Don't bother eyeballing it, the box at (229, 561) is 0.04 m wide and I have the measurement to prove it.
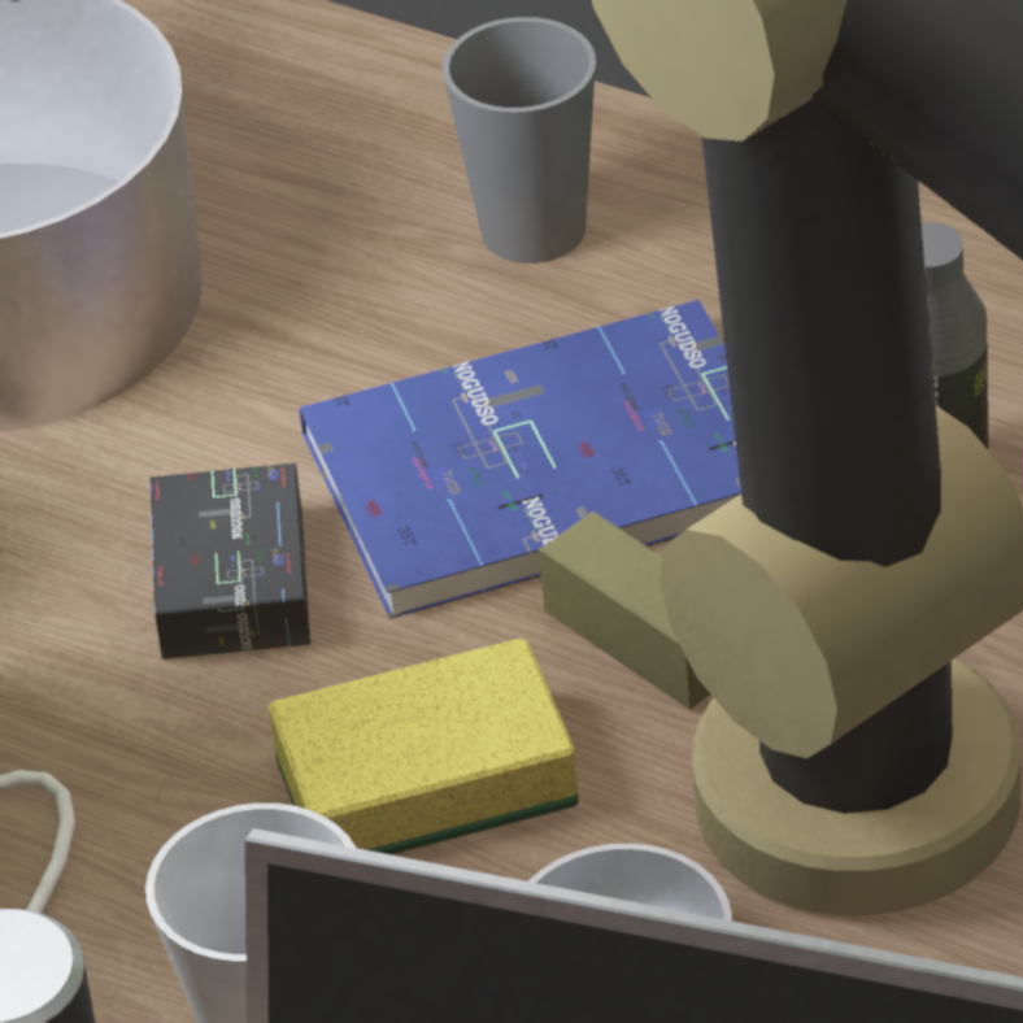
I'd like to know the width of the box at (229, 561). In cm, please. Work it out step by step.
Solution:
True span ≈ 4.0 cm (from the question)
There's nothing to calculate: the width is 4.0 cm.
